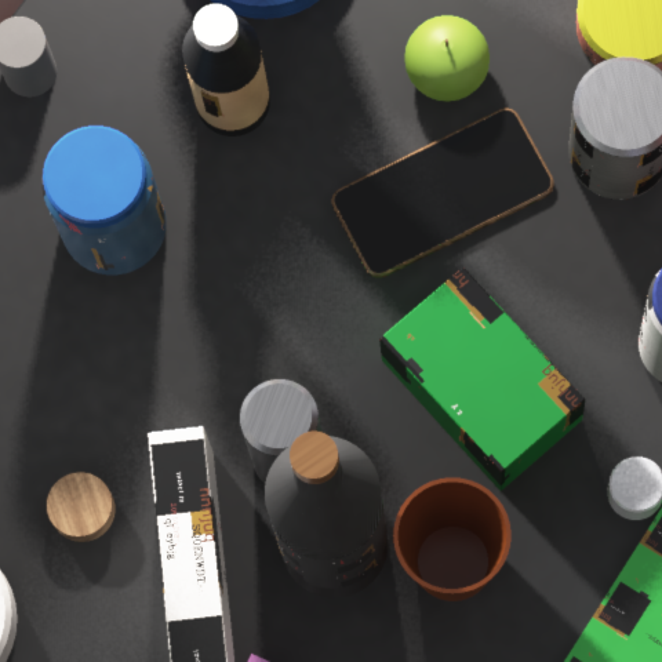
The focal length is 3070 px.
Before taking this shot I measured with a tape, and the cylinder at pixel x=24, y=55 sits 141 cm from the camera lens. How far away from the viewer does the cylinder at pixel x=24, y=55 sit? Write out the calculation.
Distance ~ 141.0 cm (your figure)
No estimate is needed, so the answer is 141.0 cm.
